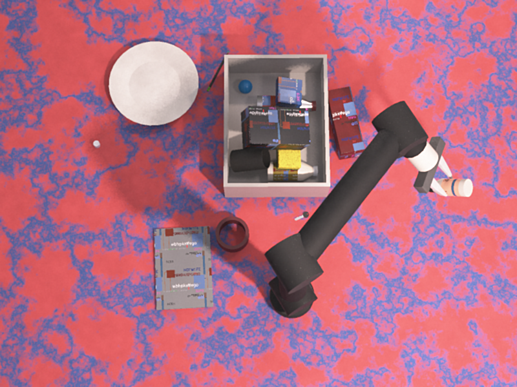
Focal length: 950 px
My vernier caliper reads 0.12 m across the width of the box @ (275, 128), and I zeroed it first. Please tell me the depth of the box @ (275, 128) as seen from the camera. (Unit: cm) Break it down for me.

Physical size ≈ 12.0 cm (from the question)
Opposite edges: (275, 149), (276, 107)
Size in pixels = √((276 − 275)² + (149 − 107)²) = 42 px
Distance = focal length × physical size / size in pixels = 950 × 12.0 / 42 = 271.4 cm
